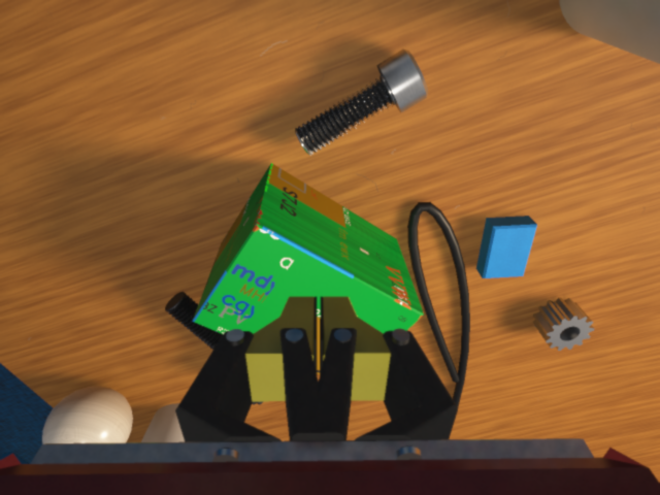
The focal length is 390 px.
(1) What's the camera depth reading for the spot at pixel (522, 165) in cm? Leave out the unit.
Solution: 22.6
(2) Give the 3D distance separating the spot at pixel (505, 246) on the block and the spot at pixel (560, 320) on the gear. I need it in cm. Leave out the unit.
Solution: 7.6
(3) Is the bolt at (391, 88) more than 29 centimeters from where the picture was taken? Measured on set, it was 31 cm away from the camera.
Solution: Yep
